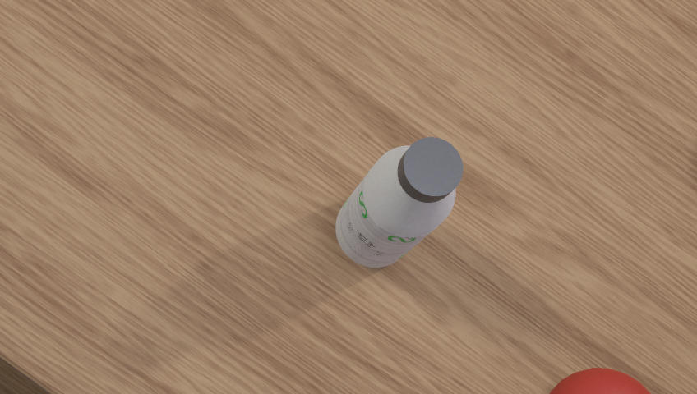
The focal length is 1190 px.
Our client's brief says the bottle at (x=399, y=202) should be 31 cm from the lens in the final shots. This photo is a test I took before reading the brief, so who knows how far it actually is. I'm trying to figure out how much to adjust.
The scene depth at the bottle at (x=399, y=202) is 60 cm.
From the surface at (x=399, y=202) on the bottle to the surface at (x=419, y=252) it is 12 cm.
